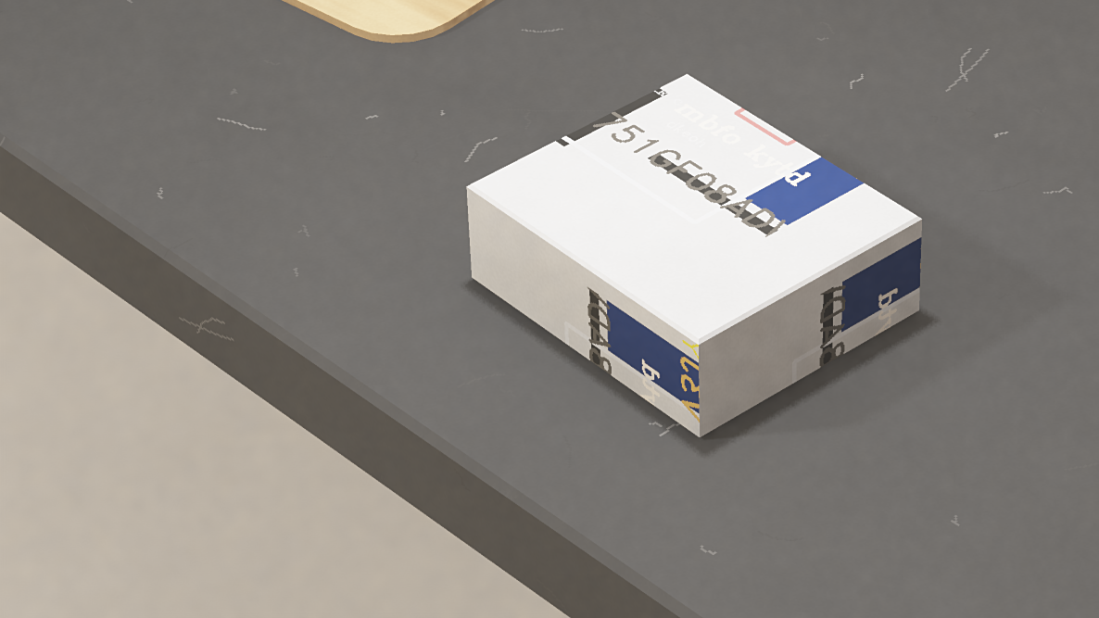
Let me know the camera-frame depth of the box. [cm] 85.5 centimeters
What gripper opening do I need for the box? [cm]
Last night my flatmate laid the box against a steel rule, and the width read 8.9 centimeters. 8.9 centimeters
